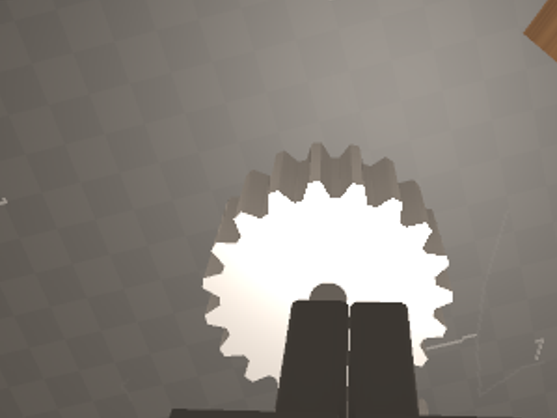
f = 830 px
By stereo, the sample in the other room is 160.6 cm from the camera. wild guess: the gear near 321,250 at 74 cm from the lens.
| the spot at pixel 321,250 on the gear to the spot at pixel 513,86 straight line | 5 cm |
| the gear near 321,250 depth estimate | 14.9 cm |
